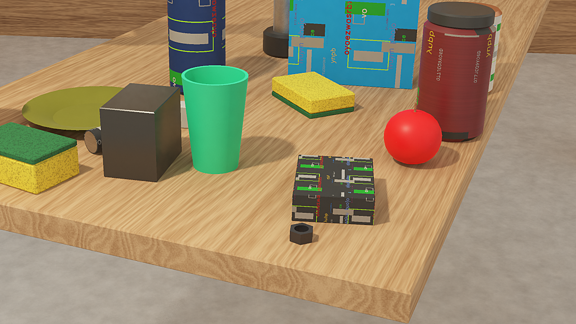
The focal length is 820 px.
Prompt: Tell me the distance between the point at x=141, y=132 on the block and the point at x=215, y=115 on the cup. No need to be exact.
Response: The 3D distance between the point at x=141, y=132 on the block and the point at x=215, y=115 on the cup comes to 7 cm.

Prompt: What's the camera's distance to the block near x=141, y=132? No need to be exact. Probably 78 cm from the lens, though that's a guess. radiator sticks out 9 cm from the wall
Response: The block near x=141, y=132 sits 79 cm from the camera.

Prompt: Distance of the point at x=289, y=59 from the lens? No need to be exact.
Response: The distance from the camera to the point at x=289, y=59 is 110 cm.

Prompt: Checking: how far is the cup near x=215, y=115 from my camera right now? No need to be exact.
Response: The camera is separated from the cup near x=215, y=115 by 80 cm.

